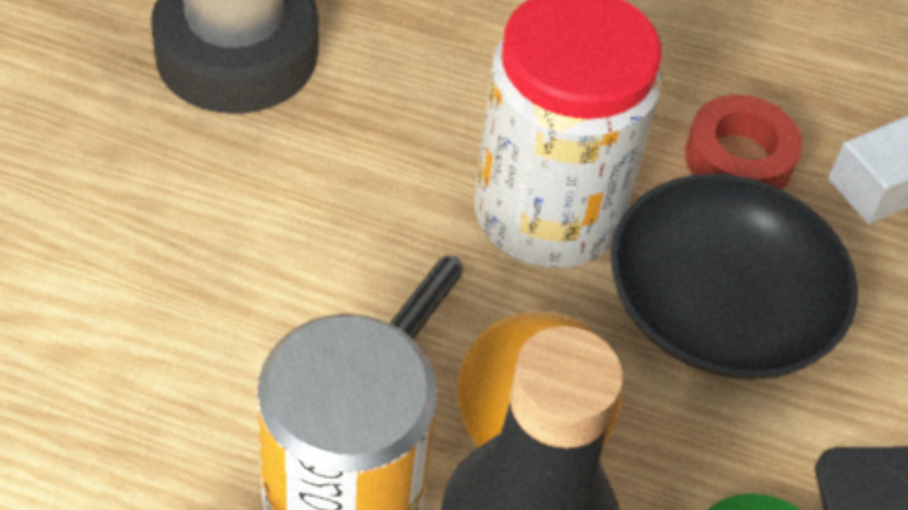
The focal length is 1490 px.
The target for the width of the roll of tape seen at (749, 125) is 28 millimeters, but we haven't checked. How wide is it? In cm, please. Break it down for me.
Distance ≈ 75.8 cm
Edges: (692, 129), (802, 149)
Span in the image = √((802 - 692)² + (149 - 129)²) = 112 px
Actual span = distance · span in the image / focal length = 75.8 · 112 / 1490 = 5.7 cm
